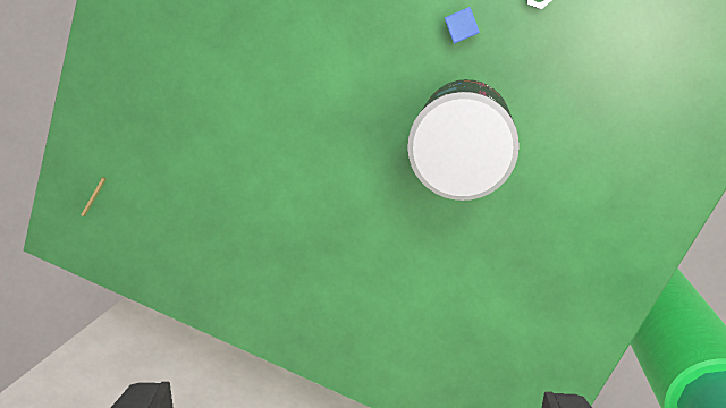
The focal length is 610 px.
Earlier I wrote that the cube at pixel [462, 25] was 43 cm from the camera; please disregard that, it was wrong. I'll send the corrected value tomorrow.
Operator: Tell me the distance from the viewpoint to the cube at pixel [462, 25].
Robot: 47.2 cm
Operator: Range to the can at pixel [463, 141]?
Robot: 40.7 cm
